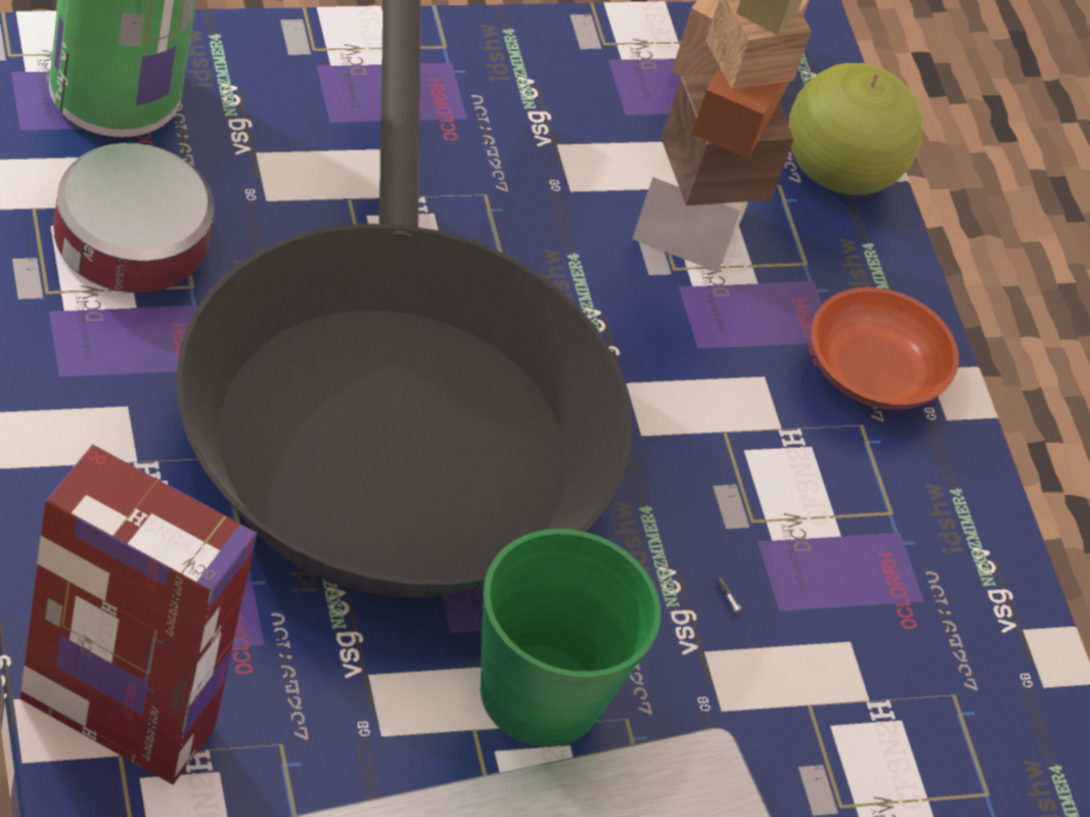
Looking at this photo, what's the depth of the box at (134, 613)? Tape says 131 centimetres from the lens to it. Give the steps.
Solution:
Depth = 131.0 cm (as stated)
So the depth is 131.0 cm.
